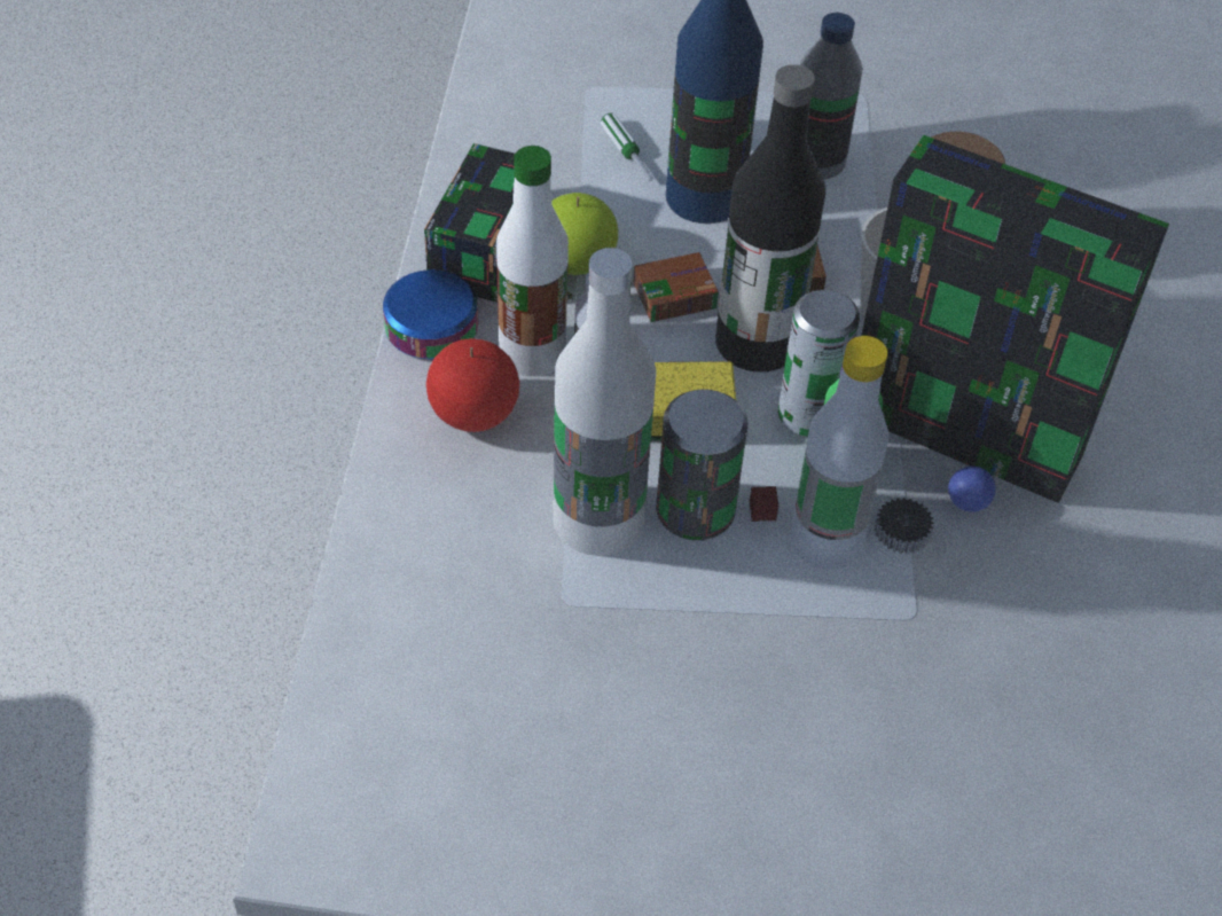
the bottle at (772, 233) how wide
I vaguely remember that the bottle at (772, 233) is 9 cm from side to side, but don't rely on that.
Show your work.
Distance ≈ 151.0 cm
Edge pixels: (730, 210), (820, 225)
Size in the image = √((820 − 730)² + (225 − 210)²) = 91 px
Focal length ≈ 1850 px
Actual size = distance × size in the image ÷ focal length = 151.0 × 91 ÷ 1850 = 7.4 cm
